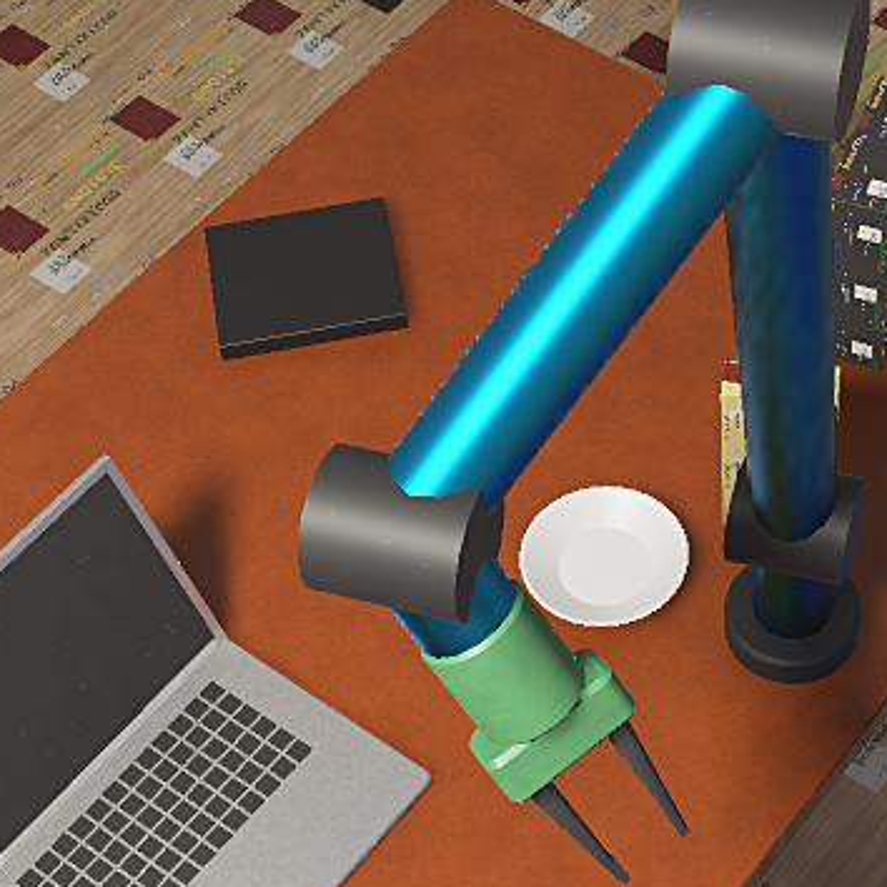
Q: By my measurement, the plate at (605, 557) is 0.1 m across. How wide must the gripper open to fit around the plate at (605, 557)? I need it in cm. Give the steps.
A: True size ~ 10.0 cm (as stated)
So the width is 10.0 cm.
